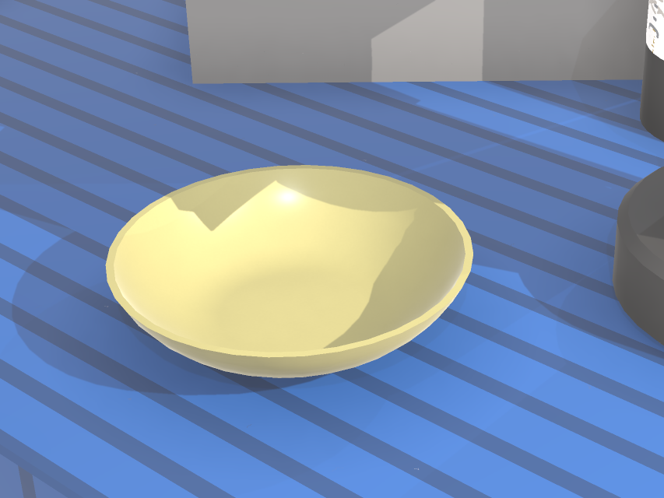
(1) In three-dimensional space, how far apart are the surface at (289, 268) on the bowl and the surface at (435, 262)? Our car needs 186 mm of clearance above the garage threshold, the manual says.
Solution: 63 mm.
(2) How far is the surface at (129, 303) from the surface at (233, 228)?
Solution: 83 mm.
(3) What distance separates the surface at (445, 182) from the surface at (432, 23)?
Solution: 113 mm.
